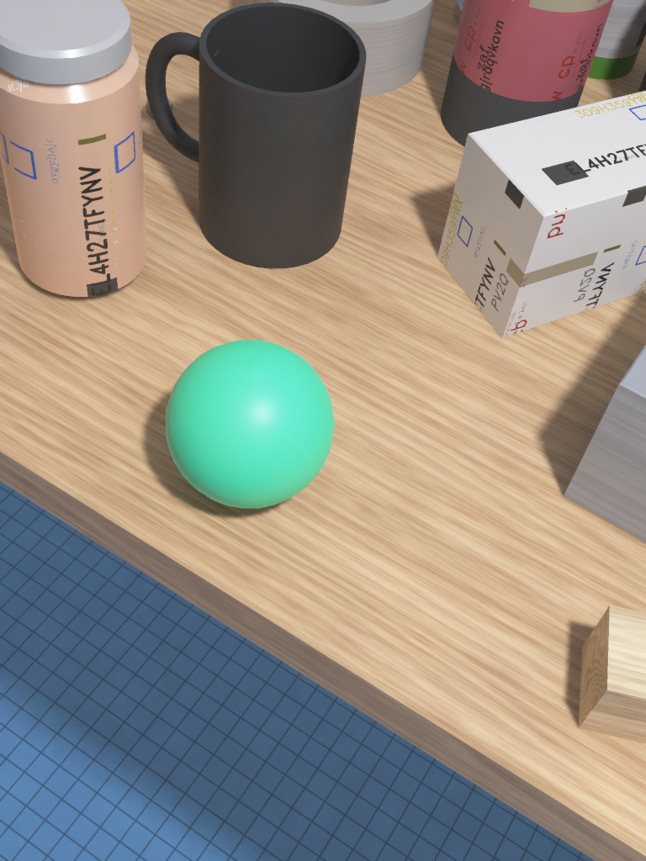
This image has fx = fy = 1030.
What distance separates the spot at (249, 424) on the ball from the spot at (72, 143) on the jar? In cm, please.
About 14 centimeters.
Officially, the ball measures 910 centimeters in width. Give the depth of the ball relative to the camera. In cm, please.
About 37.6 centimeters.
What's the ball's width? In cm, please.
910 centimeters can't be right. It looks like about 6.4 centimeters.
